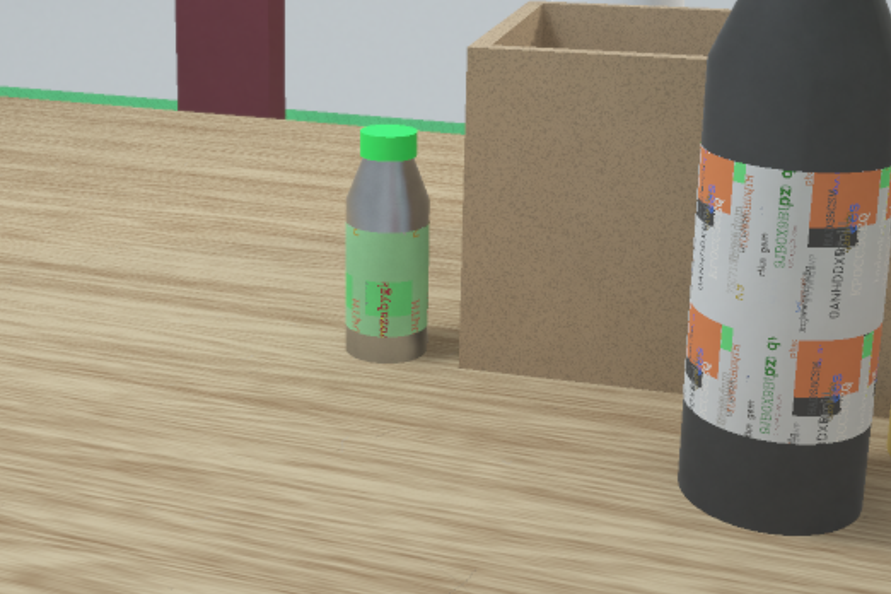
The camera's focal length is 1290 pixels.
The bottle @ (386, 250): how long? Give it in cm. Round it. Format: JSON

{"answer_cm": 13}

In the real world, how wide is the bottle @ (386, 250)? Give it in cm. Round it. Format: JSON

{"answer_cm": 4}

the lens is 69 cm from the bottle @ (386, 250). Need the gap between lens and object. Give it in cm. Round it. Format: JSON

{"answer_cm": 69}

